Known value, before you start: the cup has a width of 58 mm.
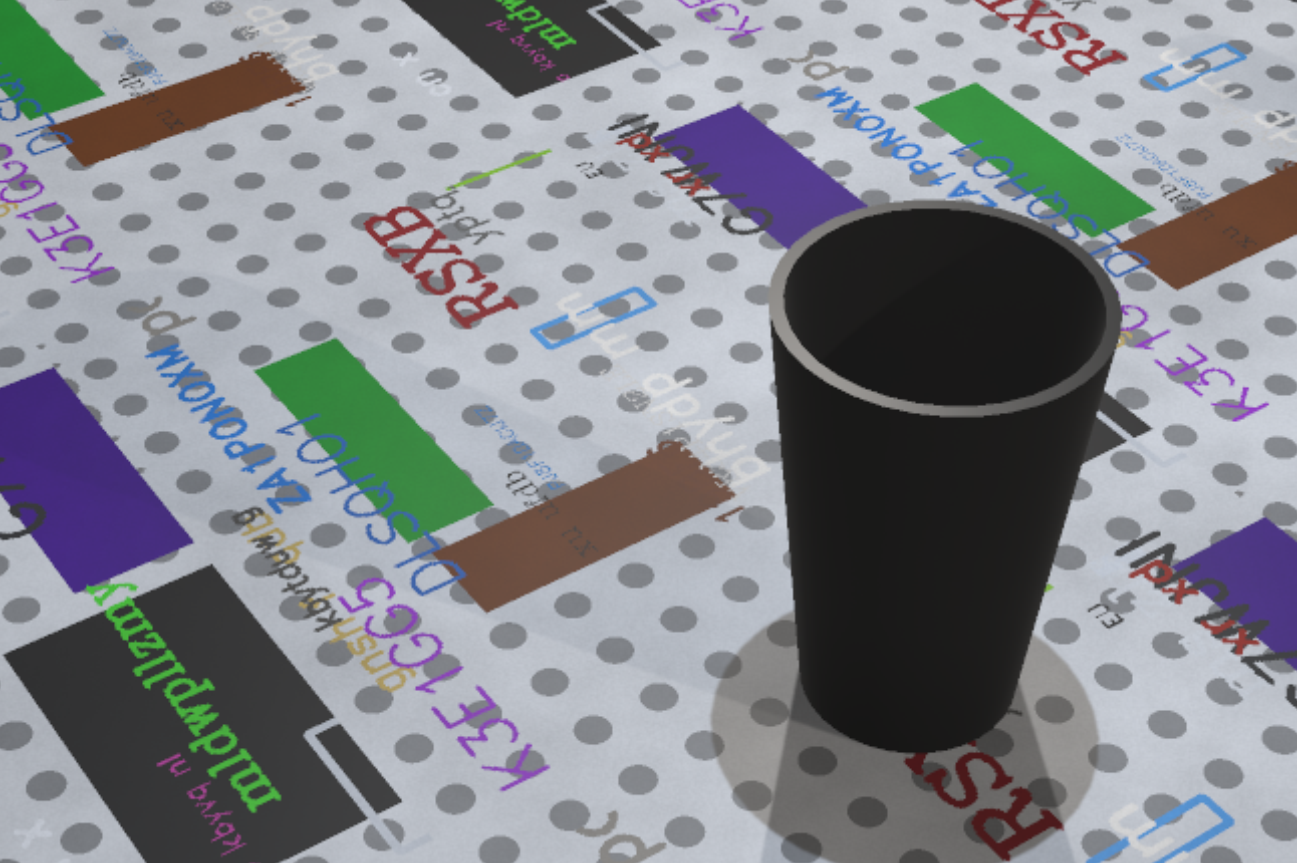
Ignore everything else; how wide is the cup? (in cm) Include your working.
Real span = 5.8 cm (as stated)
So the width is 5.8 cm.
